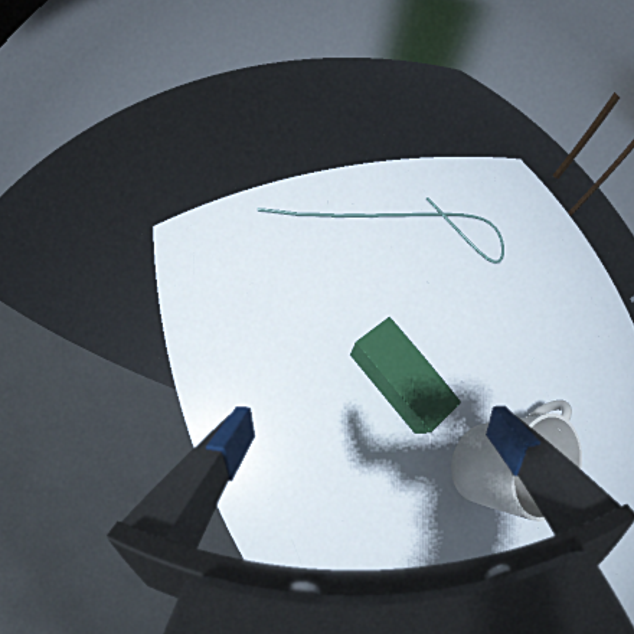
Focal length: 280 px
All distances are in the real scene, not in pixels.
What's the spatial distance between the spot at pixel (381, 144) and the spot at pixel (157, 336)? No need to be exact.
80 inches
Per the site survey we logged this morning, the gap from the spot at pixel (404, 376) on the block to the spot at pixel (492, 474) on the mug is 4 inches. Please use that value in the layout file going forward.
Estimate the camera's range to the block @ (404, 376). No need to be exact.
8 inches
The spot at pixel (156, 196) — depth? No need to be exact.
64 inches
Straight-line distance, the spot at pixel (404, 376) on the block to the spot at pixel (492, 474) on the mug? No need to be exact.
4 inches
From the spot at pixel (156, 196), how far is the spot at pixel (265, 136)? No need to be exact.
36 inches
